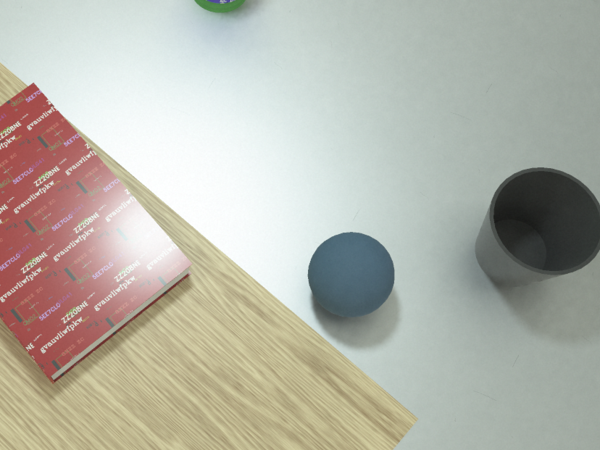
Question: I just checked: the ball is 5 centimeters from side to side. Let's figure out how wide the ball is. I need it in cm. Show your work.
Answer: Real span = 5.0 cm, as given
So the width is 5.0 cm.
